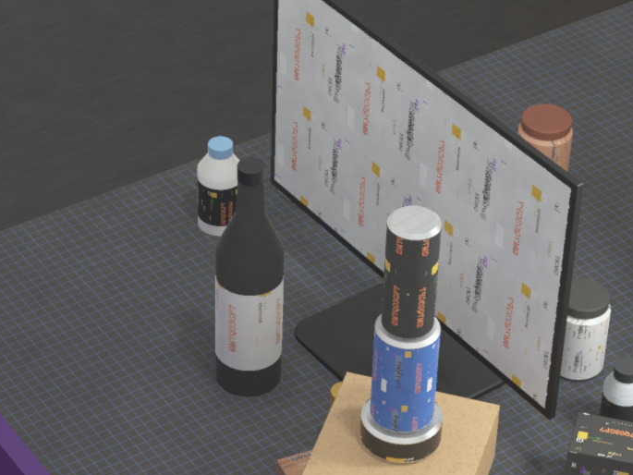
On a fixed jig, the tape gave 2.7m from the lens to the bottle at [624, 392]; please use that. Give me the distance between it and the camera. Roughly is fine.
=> The answer is 2.7m.
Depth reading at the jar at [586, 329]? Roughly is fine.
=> It's 2.8m away.
